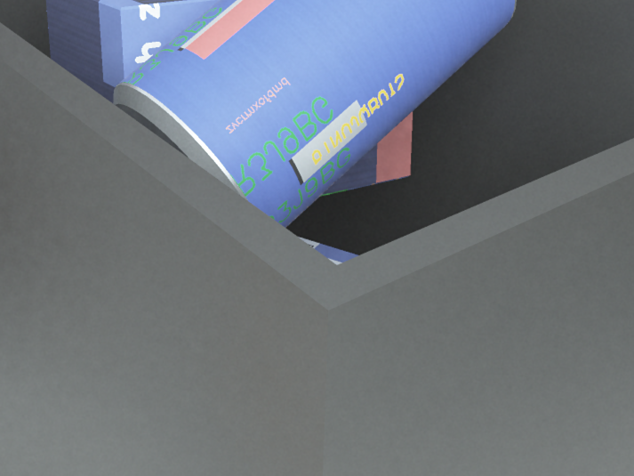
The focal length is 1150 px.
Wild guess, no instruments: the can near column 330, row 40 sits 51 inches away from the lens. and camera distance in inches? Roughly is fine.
13 inches
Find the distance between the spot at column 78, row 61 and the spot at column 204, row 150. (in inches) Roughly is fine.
4 inches
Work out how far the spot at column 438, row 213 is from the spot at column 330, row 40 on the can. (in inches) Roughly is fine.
7 inches
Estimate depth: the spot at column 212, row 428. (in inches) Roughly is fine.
11 inches
